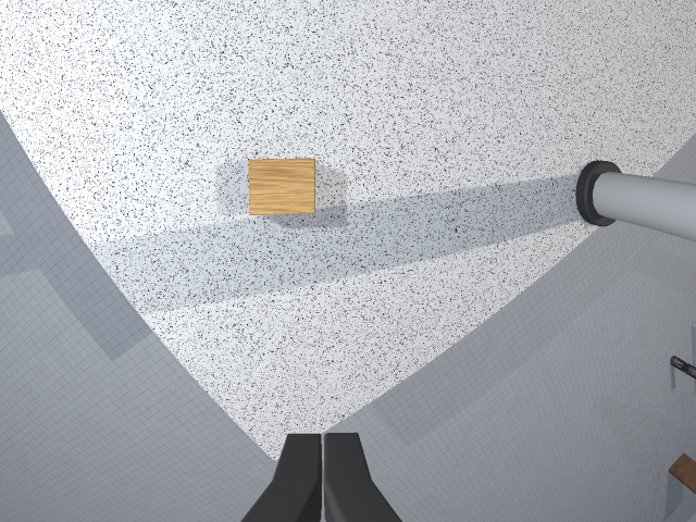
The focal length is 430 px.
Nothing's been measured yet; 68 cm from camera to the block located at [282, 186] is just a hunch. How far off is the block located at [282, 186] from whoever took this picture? It's 37.2 cm away.
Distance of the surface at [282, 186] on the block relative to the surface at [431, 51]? Around 22.7 cm.
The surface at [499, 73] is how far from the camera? It's 44.5 cm away.
